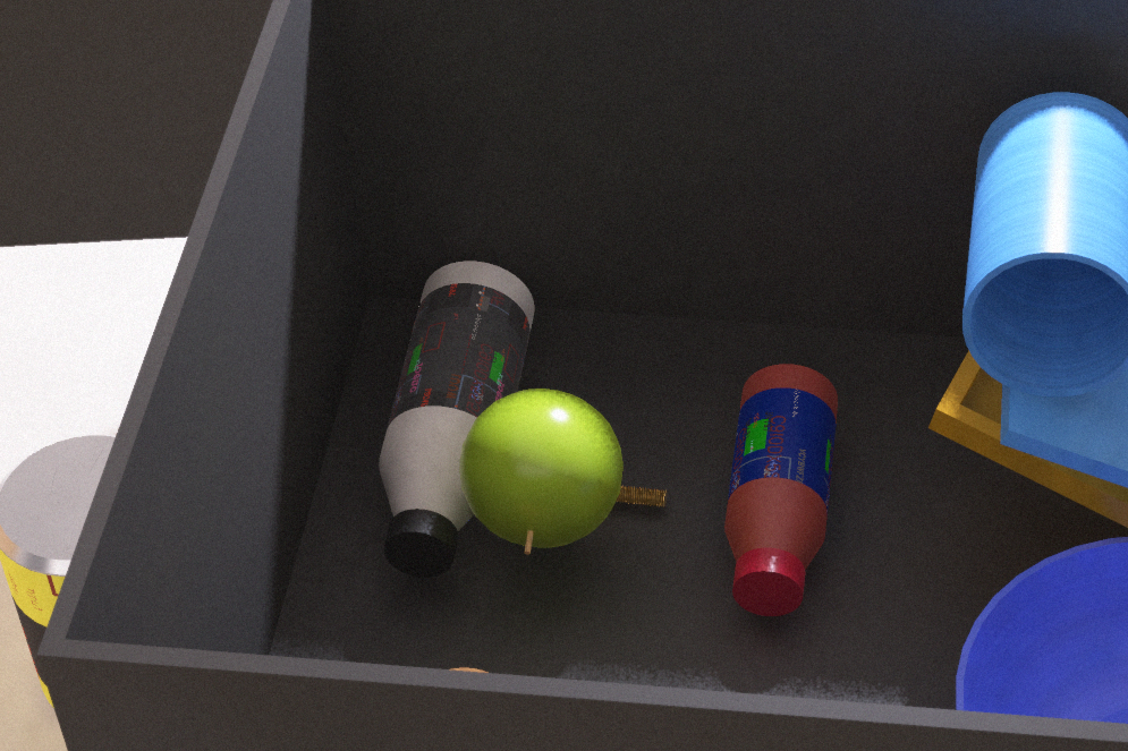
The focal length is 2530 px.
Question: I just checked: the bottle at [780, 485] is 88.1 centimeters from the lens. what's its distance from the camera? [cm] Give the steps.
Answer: Distance ≈ 88.1 cm, as given
So the depth is 88.1 cm.
